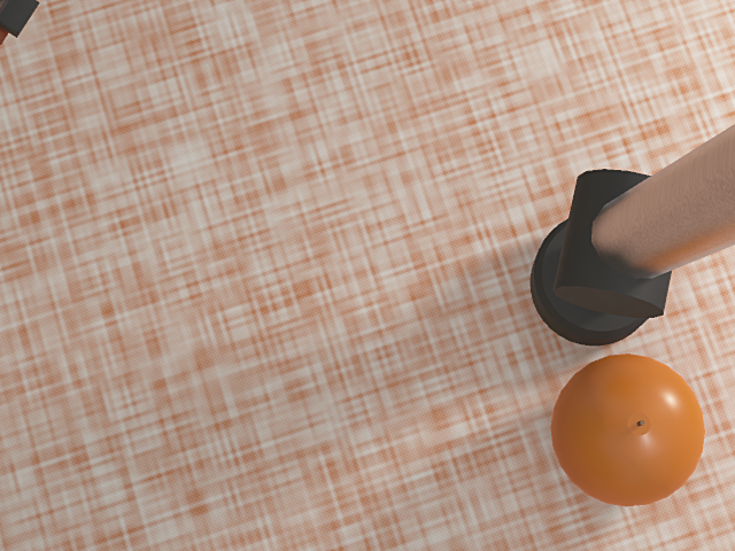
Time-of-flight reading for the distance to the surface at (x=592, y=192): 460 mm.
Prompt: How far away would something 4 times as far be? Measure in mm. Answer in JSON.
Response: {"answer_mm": 1840}

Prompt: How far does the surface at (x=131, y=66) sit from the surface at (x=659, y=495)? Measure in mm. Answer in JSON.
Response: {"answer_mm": 304}

